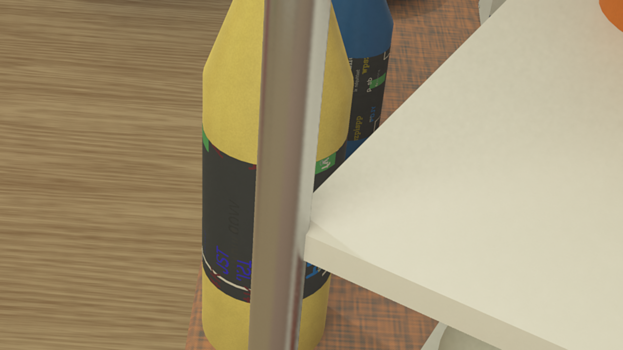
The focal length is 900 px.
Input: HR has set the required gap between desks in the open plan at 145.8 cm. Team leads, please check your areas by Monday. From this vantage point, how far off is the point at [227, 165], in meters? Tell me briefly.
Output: 0.353 m from the camera.
